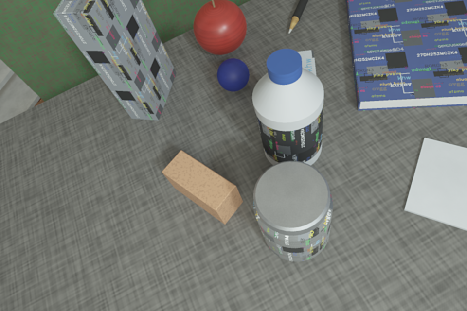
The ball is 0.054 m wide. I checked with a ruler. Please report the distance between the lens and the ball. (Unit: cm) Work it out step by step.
Actual size ≈ 5.4 cm (from the question)
Edge pixels: (217, 74), (249, 74)
Size in pixels = 249 - 217 = 32 px
Focal length ≈ 350 px
Distance from the camera = focal length · actual size / size in pixels = 350 · 5.4 / 32 = 59.1 cm
